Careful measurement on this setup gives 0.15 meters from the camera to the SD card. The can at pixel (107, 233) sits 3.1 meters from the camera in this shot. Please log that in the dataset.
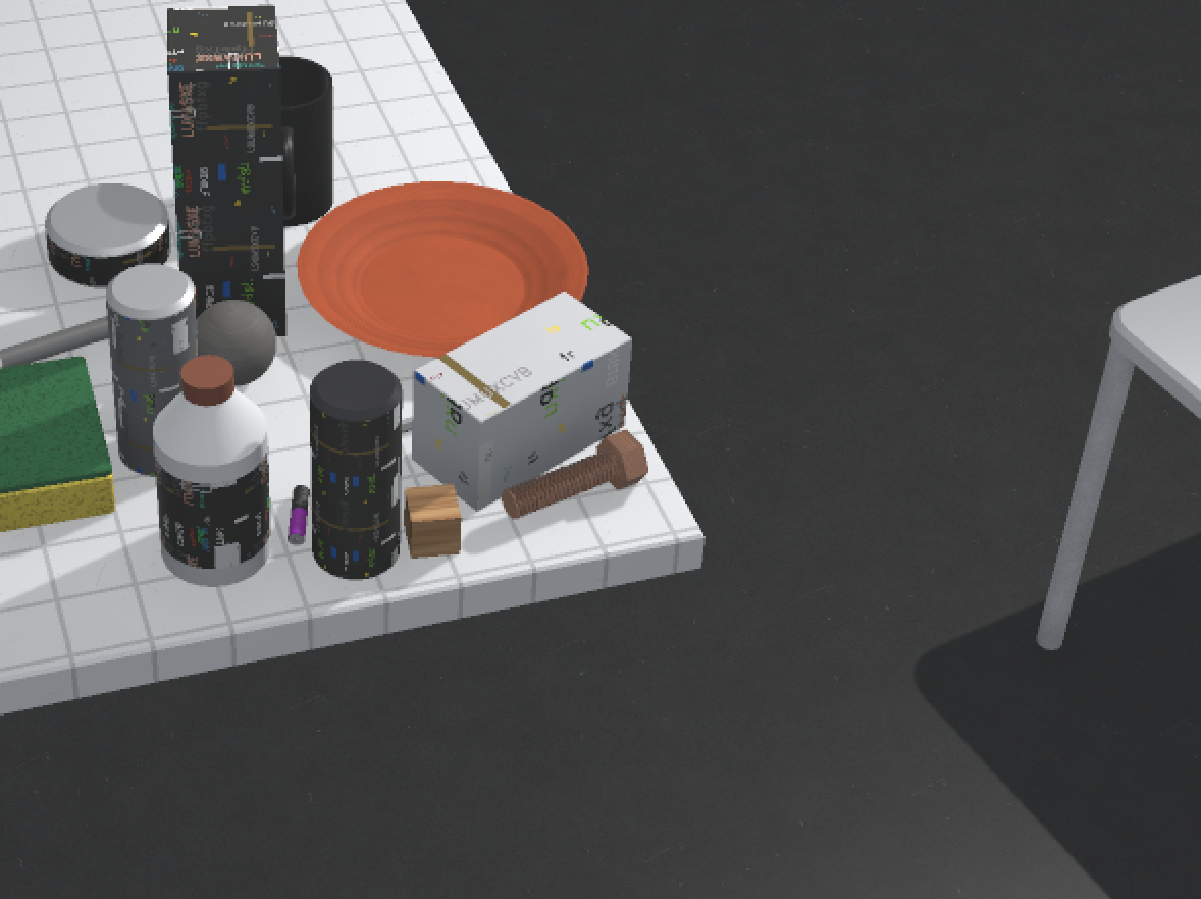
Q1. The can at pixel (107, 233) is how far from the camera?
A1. 3.1 meters

